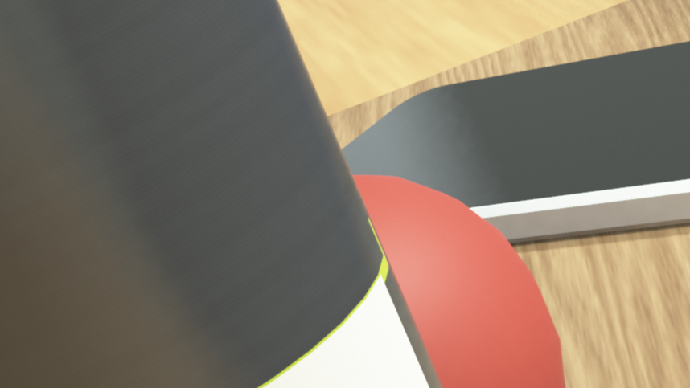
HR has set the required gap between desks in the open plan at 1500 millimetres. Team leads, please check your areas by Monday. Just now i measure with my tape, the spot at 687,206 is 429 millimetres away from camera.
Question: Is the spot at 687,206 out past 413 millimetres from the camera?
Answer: yep

